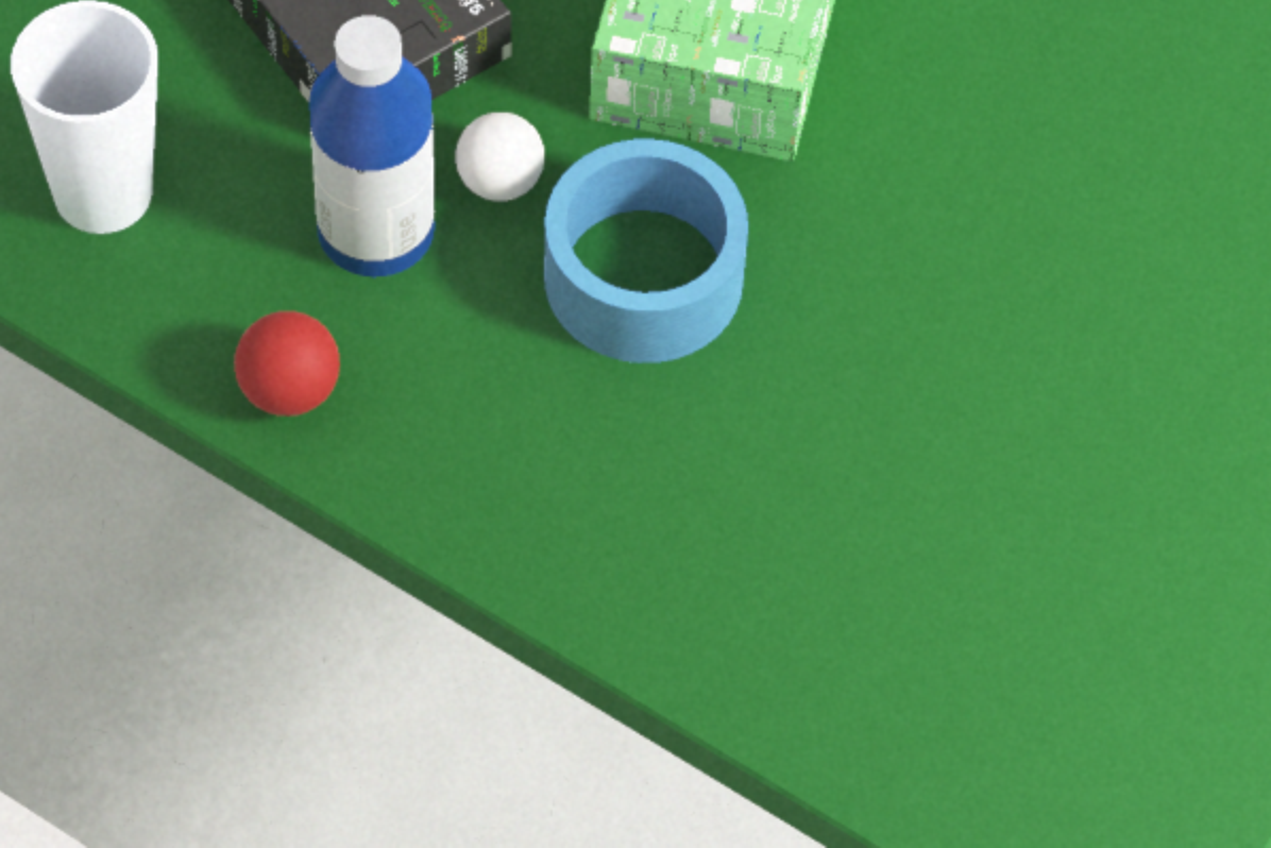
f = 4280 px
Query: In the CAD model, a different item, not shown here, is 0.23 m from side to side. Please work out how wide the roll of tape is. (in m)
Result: 0.09
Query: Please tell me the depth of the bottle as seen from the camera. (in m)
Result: 1.96
